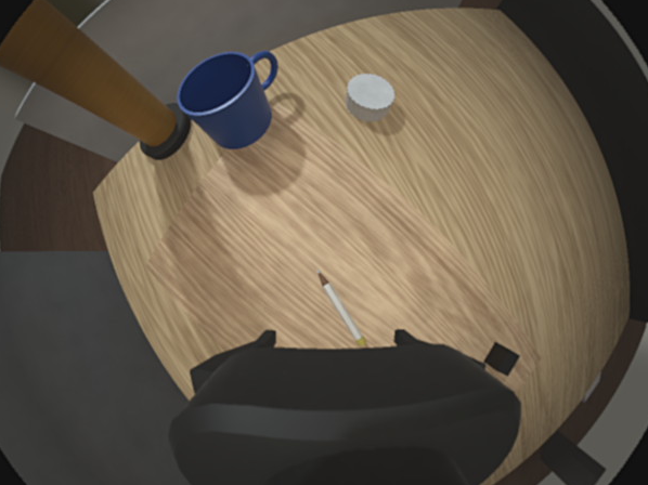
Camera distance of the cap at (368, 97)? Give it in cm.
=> 24 cm
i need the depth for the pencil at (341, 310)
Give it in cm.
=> 25.5 cm
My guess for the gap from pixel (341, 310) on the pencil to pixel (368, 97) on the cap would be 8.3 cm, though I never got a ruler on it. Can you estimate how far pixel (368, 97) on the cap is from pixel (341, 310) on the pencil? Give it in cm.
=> 25.2 cm
